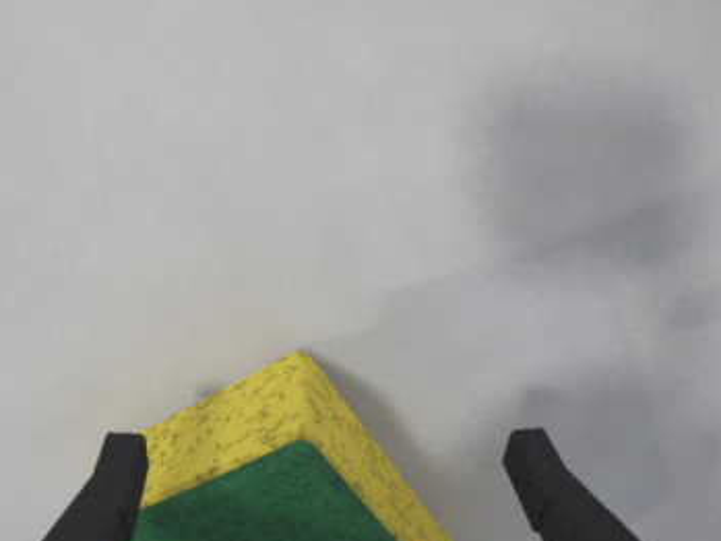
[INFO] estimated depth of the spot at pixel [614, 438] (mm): 168
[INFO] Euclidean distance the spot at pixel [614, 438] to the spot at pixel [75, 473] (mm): 157
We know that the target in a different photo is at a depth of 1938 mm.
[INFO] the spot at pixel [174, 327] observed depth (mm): 136
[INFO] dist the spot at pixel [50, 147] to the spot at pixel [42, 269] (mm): 29
